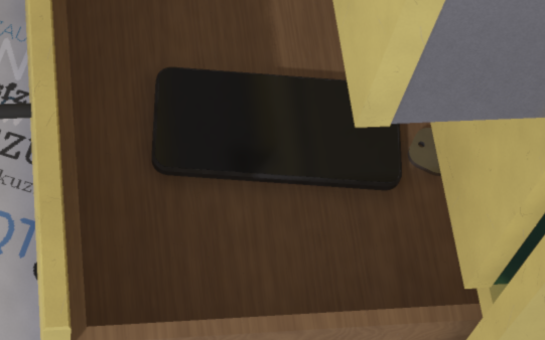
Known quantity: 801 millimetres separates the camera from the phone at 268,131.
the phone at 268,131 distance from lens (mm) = 801
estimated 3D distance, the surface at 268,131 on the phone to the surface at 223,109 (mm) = 30
